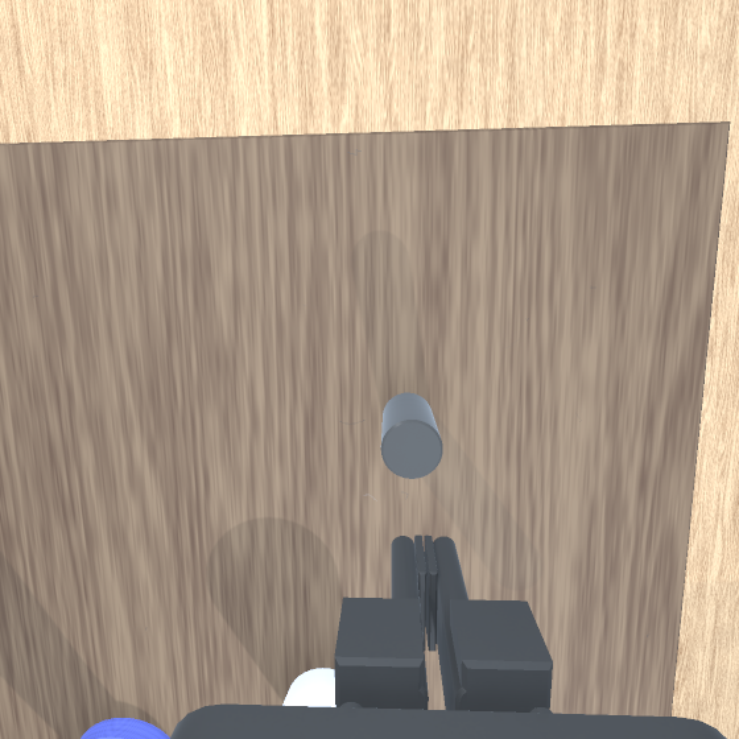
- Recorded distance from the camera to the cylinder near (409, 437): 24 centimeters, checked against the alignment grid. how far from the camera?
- 24 centimeters
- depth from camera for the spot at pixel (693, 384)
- 29.4 centimeters
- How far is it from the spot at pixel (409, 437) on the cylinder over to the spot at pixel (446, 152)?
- 16.3 centimeters
